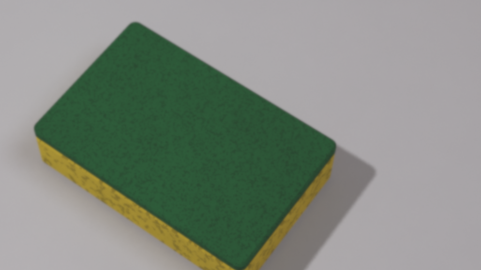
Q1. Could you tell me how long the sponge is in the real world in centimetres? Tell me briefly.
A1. Somewhere around 11.4 cm.

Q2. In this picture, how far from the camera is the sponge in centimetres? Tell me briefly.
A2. 46.7 cm from the camera.

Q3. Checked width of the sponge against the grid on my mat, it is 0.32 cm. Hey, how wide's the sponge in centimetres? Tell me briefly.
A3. I think there's been a mix-up: it looks like 7.6 cm, not 0.32 cm.

